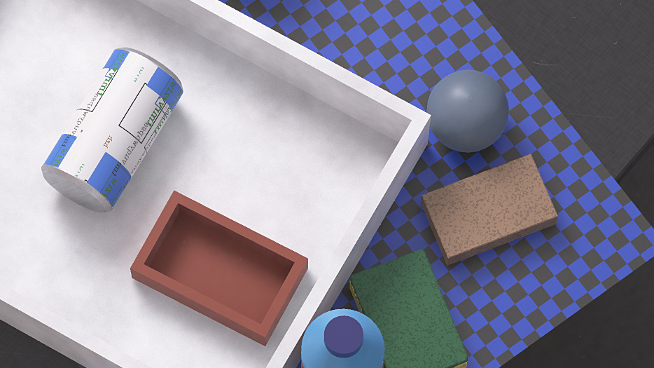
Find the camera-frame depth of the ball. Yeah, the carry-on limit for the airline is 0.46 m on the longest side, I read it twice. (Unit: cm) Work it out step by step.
Real size ~ 6.6 cm
Edge pixels: (438, 140), (496, 82)
Size in the image = sqrt((496 - 438)**2 + (140 - 82)**2) = 82 px
Focal length ~ 3340 px
Distance = focal length * real size / size in the image = 3340 * 6.6 / 82 = 268.8 cm
